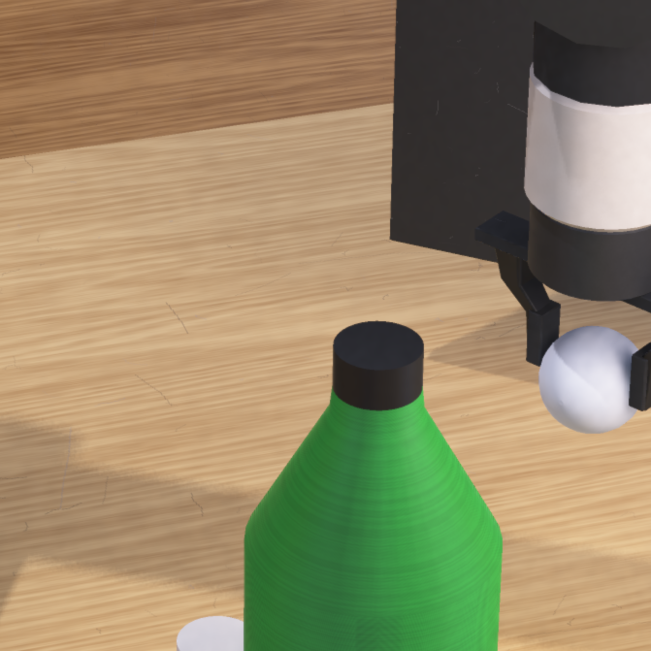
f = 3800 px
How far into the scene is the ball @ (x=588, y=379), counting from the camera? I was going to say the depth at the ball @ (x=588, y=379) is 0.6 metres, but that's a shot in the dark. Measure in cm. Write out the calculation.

True size ~ 3.6 cm
Endpoints: (538, 378), (629, 380)
Apparent size = sqrt((629 - 538)**2 + (380 - 378)**2) = 91 px
Distance from the camera = focal length * true size / apparent size = 3800 * 3.6 / 91 = 150.3 cm
